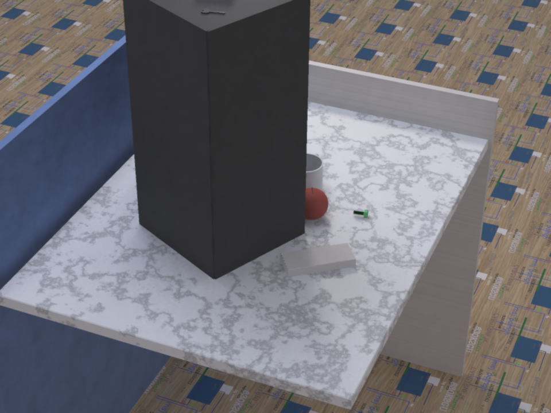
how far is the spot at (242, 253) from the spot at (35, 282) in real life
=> 1.5 feet.
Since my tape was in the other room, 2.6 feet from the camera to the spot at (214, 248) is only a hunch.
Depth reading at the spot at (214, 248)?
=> 8.5 feet.
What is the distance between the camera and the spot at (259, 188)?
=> 8.6 feet.
